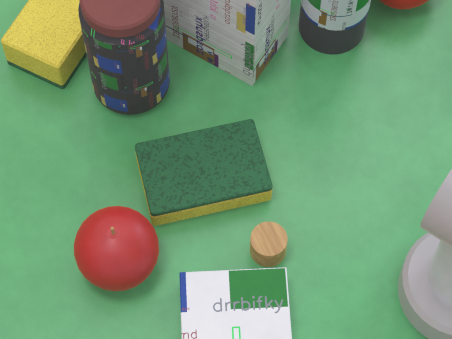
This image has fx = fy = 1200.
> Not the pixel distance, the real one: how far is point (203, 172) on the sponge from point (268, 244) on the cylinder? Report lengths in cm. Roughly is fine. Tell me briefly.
About 8 centimeters.
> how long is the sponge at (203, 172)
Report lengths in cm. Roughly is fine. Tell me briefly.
Estimated 10 centimeters.
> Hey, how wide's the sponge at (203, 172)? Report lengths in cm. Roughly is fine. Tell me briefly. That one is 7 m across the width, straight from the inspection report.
7 m can't be right. It looks like about 7 centimeters.
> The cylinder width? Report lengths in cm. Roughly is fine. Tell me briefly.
My estimate is 3 centimeters.
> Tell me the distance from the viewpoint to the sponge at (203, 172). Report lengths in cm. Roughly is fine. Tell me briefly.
The depth is 99 centimeters.
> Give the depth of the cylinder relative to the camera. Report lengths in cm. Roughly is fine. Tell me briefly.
Somewhere near 96 centimeters.
